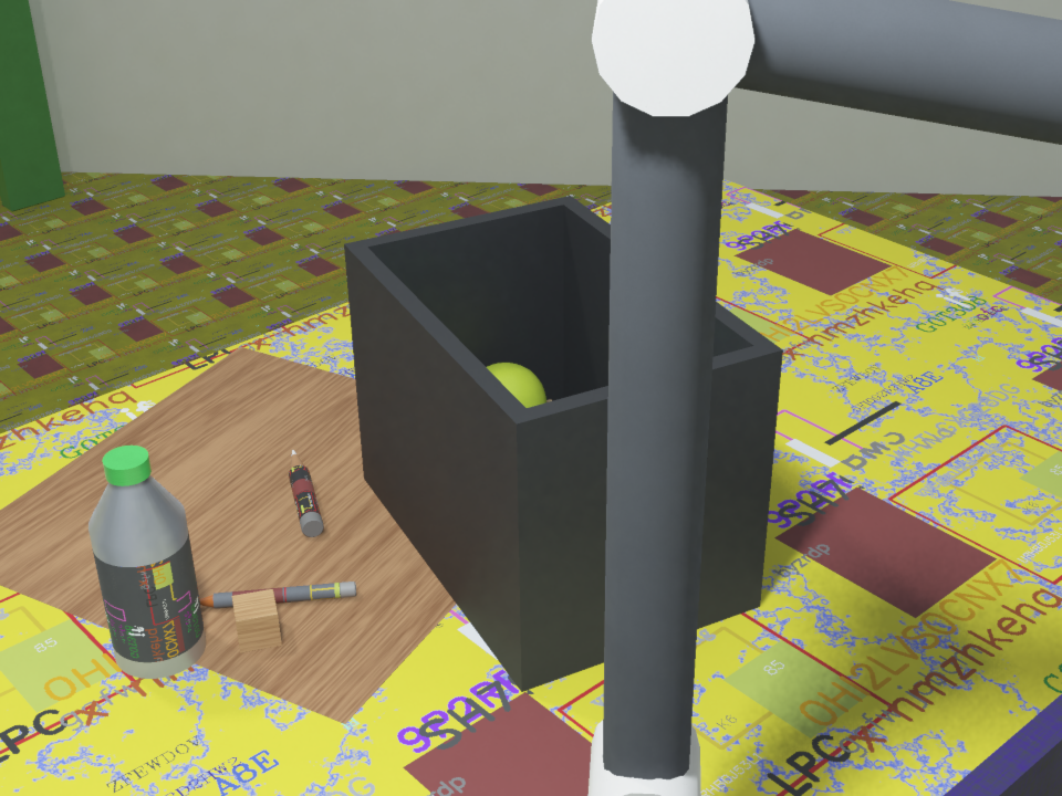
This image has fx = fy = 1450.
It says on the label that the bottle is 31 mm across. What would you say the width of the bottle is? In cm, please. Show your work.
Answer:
True size ≈ 3.1 cm, as given
Answer: 3.1 cm
